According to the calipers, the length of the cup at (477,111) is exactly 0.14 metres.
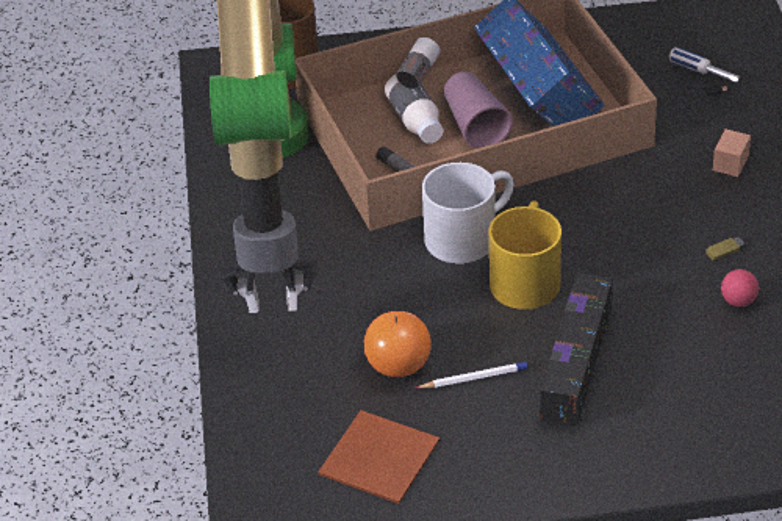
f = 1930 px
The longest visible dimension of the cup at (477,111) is 0.14 metres.
